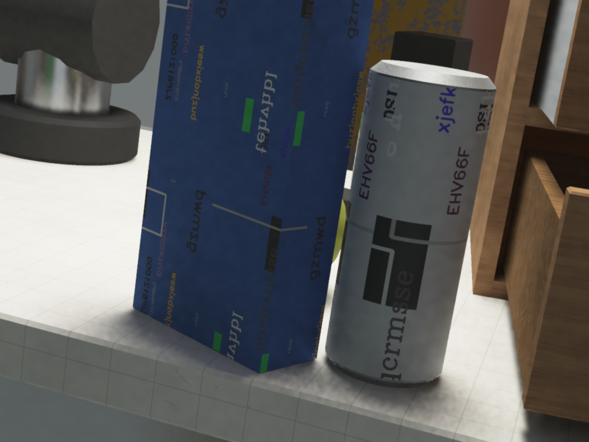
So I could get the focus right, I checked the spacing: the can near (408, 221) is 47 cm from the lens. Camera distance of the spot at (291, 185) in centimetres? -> 46.5 cm
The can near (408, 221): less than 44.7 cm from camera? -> Nope
